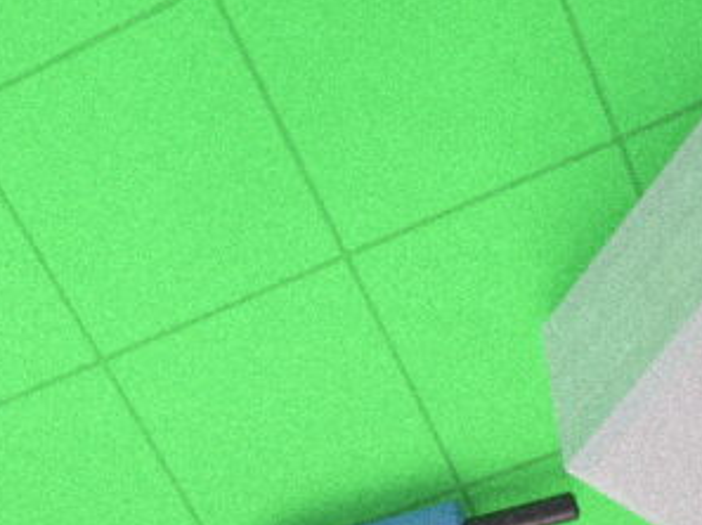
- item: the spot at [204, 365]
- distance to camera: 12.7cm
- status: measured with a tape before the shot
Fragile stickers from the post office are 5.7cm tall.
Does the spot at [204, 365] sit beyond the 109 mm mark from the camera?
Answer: yes
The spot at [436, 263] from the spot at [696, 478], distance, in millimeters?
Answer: ~43 mm
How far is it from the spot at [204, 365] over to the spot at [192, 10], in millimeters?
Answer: ~41 mm
